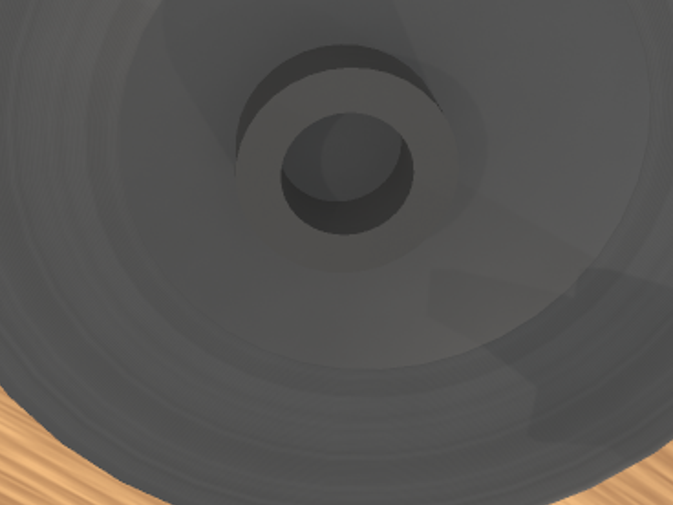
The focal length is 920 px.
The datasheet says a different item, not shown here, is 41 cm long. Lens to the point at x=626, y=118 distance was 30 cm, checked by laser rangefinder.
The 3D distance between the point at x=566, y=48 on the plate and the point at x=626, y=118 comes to 3 cm.
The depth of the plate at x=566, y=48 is 29 cm.
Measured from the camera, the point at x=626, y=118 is 30 cm away.
